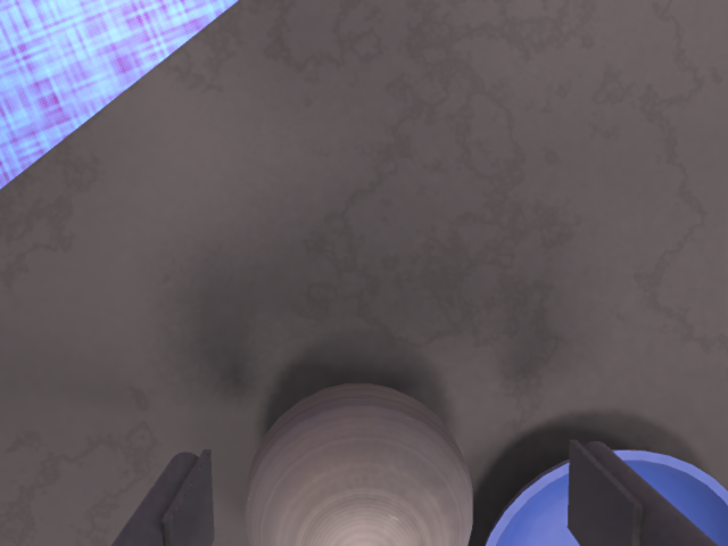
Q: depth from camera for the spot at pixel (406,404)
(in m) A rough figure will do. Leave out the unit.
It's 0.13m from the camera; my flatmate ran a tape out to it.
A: 0.13
